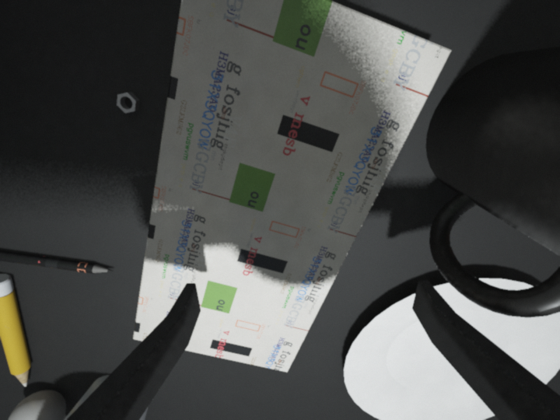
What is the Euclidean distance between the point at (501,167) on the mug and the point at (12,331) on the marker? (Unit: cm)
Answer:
33.3 cm
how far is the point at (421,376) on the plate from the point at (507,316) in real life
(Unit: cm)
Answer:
9 cm
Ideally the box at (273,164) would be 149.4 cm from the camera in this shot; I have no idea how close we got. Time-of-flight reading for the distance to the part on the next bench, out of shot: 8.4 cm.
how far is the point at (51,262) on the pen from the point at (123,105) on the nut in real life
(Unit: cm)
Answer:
12.6 cm
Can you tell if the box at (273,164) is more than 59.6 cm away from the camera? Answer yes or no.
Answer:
no
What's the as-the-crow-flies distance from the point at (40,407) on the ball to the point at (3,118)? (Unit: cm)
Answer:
24 cm
